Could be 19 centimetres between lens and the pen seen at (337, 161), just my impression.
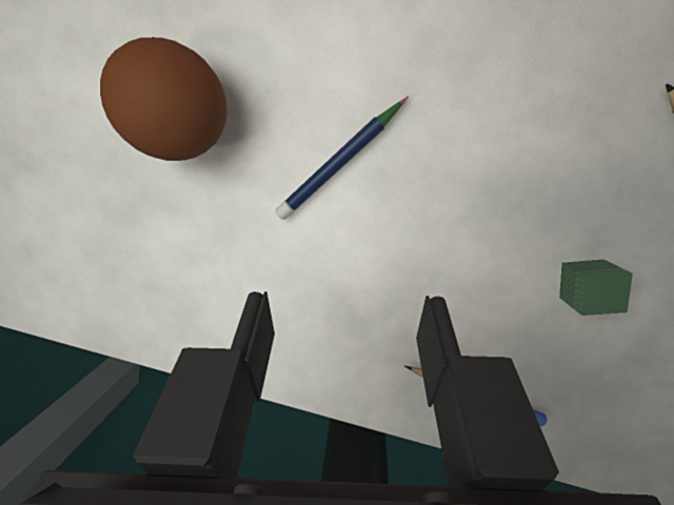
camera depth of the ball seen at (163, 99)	14.7 centimetres
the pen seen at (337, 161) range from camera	19.2 centimetres
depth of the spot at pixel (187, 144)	16.4 centimetres
